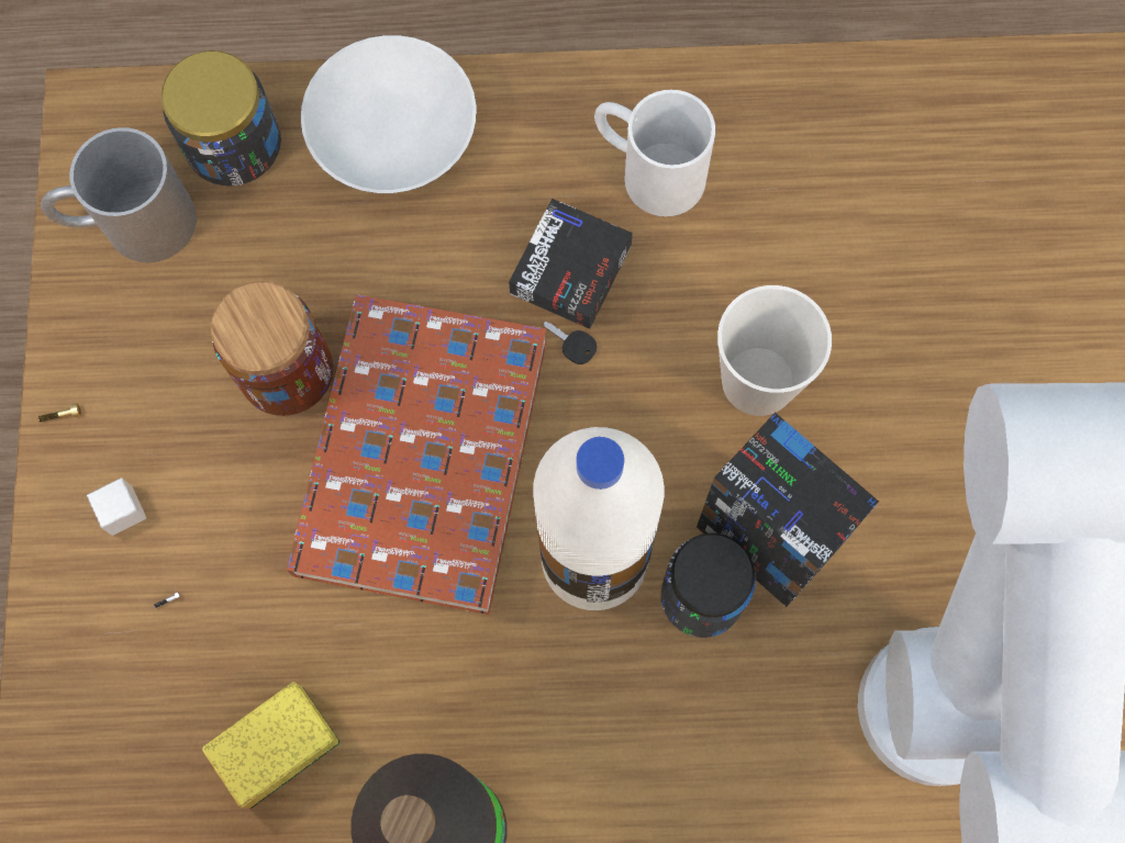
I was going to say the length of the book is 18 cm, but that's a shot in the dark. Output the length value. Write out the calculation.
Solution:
Depth ~ 120.6 cm
Edge pixels: (387, 594), (447, 310)
Size in pixels = sqrt((447 - 387)**2 + (594 - 310)**2) = 290 px
Focal length ~ 1470 px
Actual size = depth * size in pixels / focal length = 120.6 * 290 / 1470 = 23.8 cm
